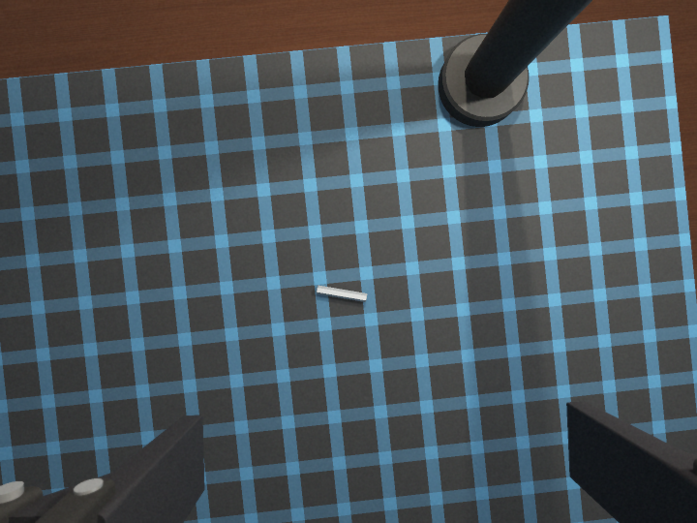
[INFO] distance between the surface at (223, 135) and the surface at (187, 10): 102.1 cm.
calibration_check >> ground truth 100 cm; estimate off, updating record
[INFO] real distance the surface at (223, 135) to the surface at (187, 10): 100 cm.
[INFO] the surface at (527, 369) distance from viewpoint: 39.2 cm.
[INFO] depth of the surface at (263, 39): 110.1 cm.
